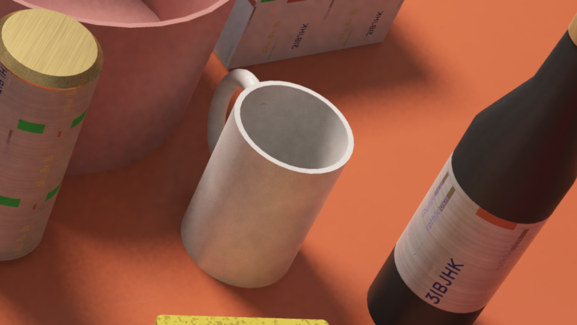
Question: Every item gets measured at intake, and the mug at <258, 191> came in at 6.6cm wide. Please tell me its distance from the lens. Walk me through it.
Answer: True span ≈ 6.6 cm (as stated)
Edges: (205, 168), (325, 202)
Span in the image = sqrt((325 - 205)^2 + (202 - 168)^2) = 125 px
Focal length ≈ 1420 px
Distance from the camera = focal length * true span / span in the image = 1420 * 6.6 / 125 = 75.0 cm
